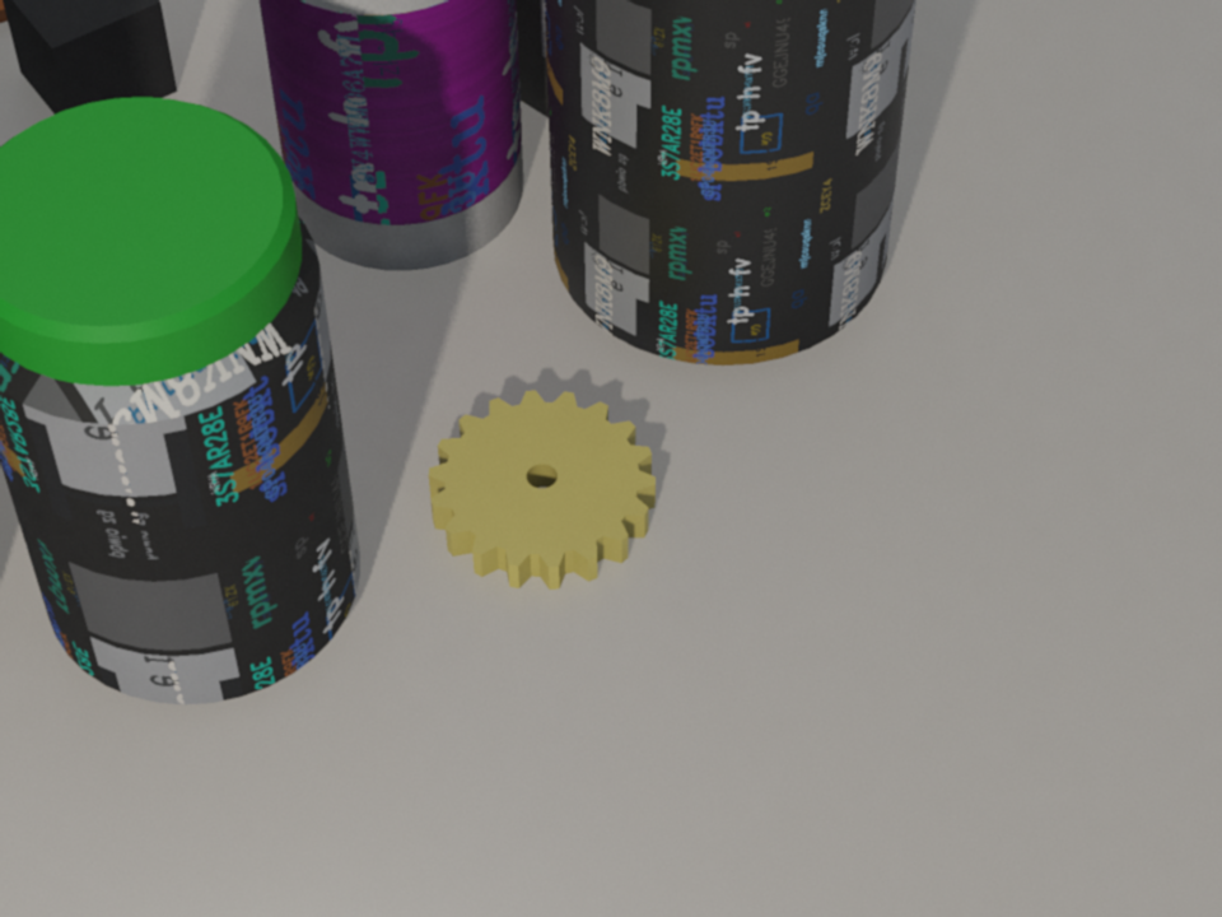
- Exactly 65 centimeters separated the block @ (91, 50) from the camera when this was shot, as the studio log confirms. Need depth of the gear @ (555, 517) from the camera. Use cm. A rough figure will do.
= 57
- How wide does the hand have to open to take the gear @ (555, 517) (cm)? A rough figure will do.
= 5
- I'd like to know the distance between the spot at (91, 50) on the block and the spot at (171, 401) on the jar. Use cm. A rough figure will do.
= 21
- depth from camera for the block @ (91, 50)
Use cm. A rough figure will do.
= 65
